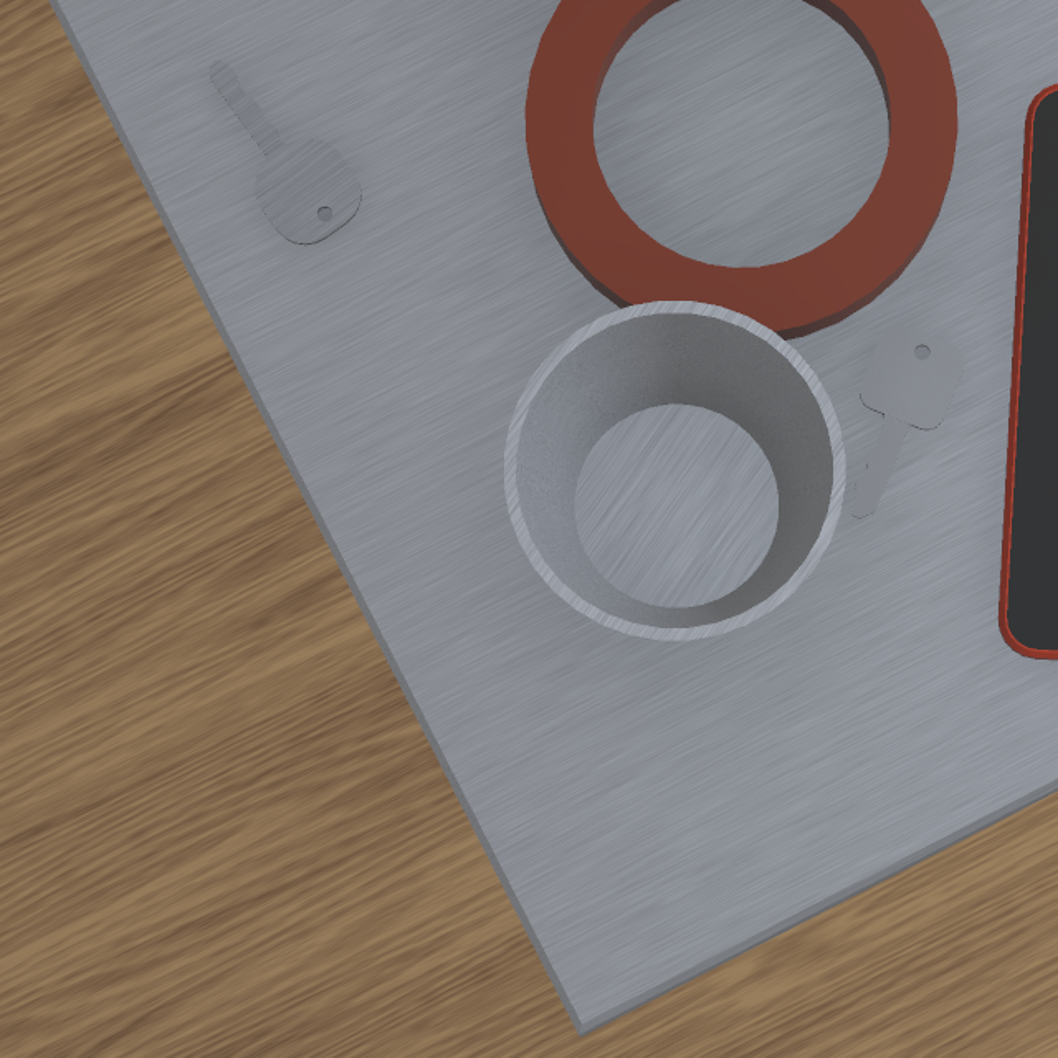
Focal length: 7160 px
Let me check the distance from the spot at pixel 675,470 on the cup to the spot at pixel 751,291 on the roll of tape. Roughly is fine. It comes to 5cm.
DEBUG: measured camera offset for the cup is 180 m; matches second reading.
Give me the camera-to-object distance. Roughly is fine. About 183cm, going by the photo. Is 180 m a typo?
